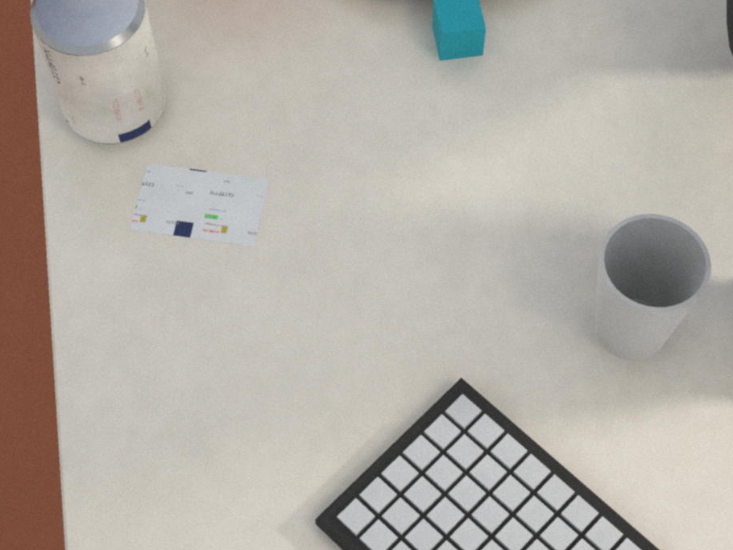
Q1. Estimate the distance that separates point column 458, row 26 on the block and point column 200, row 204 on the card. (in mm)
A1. Measured in 3D, the distance from point column 458, row 26 on the block to point column 200, row 204 on the card is 222 mm.

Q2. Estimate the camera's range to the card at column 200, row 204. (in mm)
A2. Relative to the camera, the card at column 200, row 204 sits at a depth of 957 mm.

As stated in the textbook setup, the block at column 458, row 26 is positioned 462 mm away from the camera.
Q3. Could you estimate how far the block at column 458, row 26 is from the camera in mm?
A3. The block at column 458, row 26 has a depth from the camera of 462 mm.

